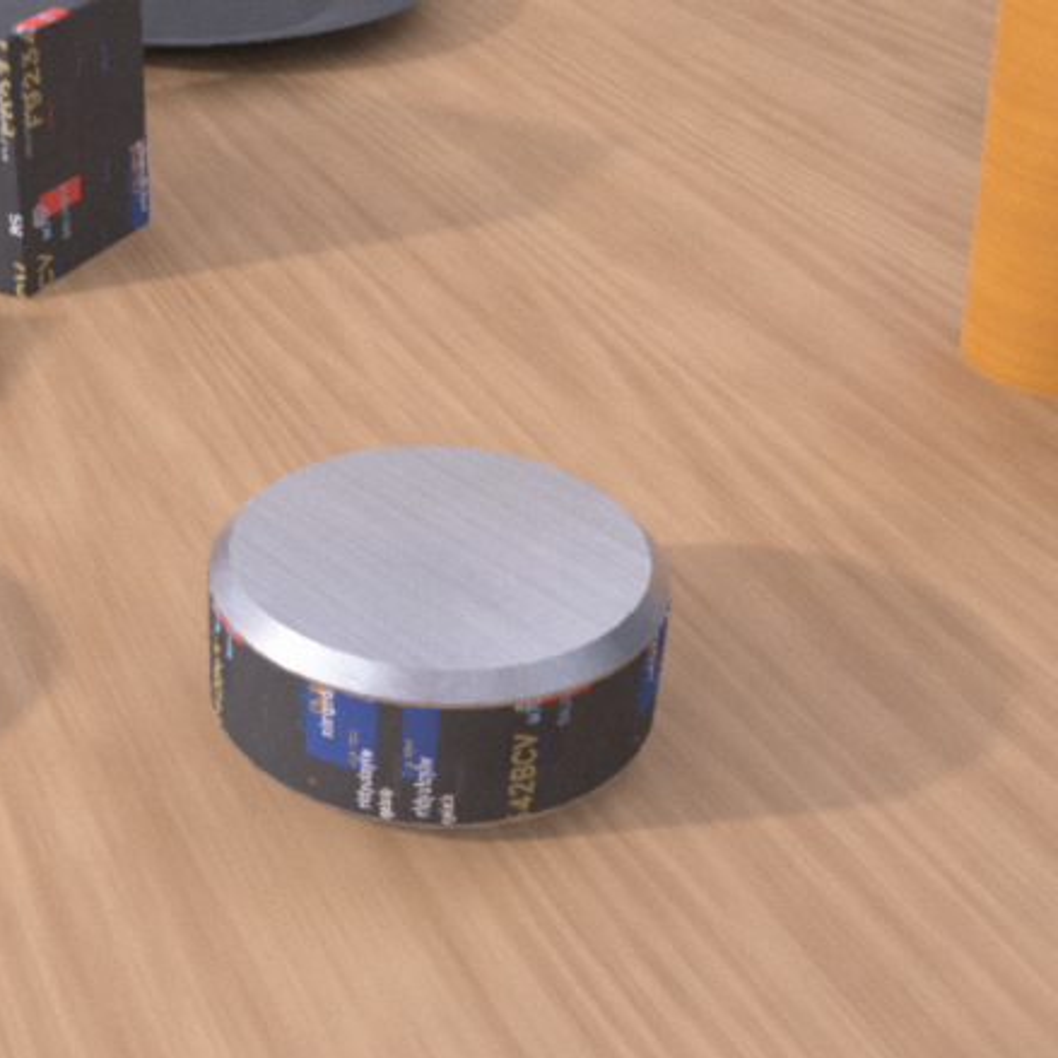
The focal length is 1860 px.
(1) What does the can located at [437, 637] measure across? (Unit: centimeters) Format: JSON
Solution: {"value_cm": 8}
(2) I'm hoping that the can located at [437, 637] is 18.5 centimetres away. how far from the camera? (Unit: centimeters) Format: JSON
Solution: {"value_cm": 31.7}
